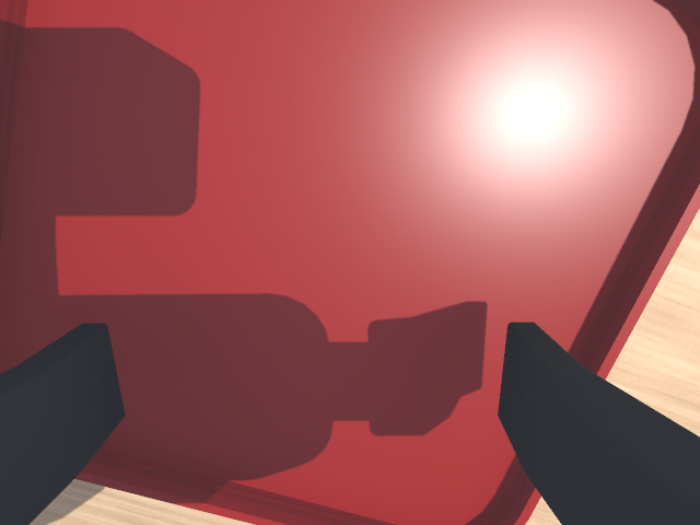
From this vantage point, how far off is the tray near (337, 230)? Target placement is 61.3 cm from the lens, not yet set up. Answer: Approximately 9.5 cm.
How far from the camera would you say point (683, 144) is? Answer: It's 9 cm away.
